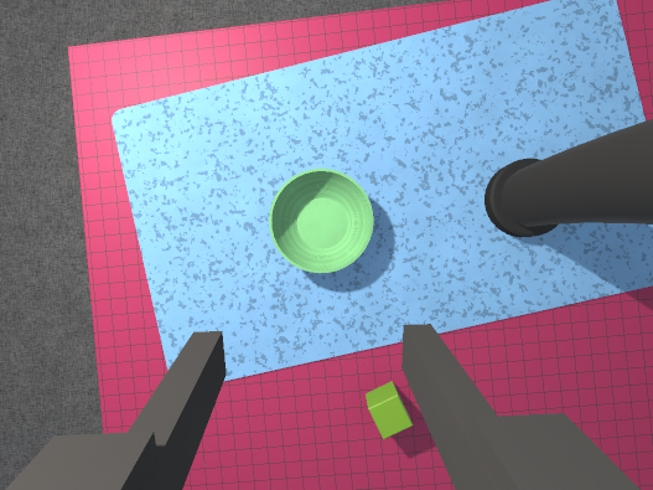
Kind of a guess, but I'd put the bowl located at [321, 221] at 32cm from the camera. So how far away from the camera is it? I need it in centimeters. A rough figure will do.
~45cm
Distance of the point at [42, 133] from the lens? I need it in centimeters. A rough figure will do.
~109cm
